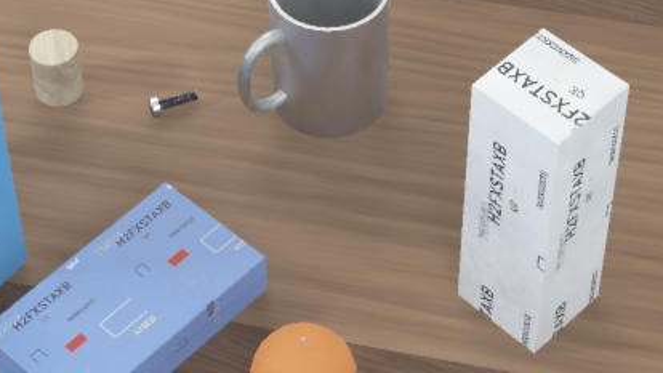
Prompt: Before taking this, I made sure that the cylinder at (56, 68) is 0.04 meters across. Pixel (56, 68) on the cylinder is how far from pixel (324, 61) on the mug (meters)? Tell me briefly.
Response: Straight line: 0.23 meters.

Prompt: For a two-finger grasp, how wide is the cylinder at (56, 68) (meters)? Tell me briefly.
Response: Using the given value, 0.04 meters.

